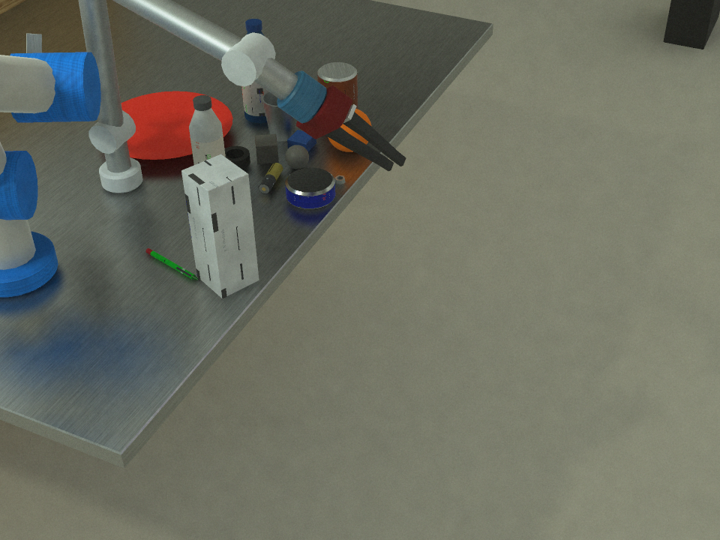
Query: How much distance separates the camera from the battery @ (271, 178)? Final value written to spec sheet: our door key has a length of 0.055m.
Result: 1.74m.
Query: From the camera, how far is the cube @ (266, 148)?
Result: 1.79m.
